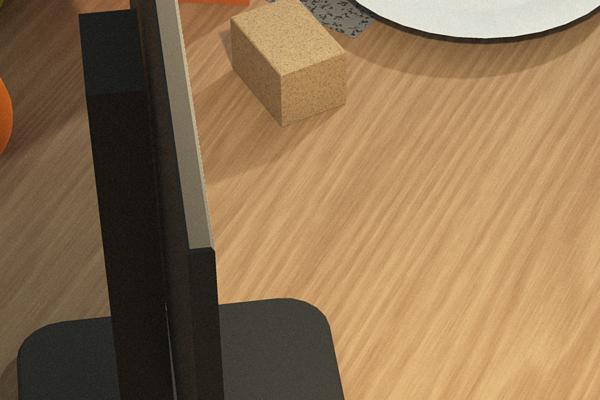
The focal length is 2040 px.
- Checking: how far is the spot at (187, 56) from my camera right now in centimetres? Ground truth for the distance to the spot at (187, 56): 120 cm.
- 120 cm
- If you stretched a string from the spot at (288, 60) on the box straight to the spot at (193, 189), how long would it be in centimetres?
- 59.5 cm
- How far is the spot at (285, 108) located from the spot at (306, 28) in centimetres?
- 4.9 cm
